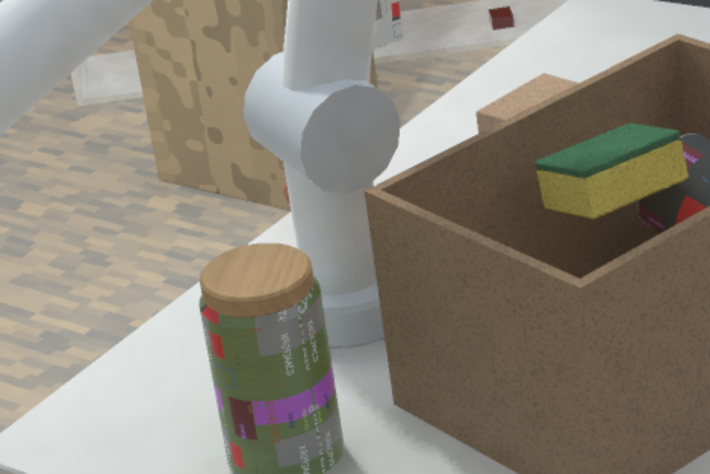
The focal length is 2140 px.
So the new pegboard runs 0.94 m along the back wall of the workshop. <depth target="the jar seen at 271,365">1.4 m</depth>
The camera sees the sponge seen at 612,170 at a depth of 1.46 m.
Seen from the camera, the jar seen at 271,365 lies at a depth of 1.4 m.
